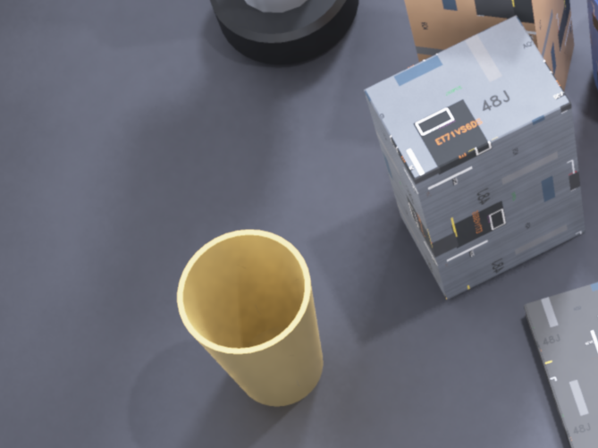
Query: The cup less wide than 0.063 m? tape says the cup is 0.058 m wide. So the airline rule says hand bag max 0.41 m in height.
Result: yes
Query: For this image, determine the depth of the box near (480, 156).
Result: 0.879 m
